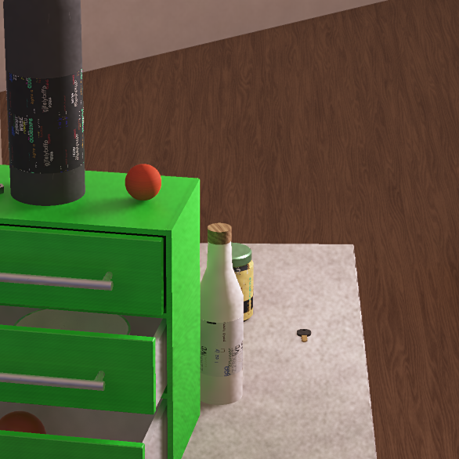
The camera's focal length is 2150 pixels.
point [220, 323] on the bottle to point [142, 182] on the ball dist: 0.3 m
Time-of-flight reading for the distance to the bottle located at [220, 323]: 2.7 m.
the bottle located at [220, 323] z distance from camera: 2.7 m
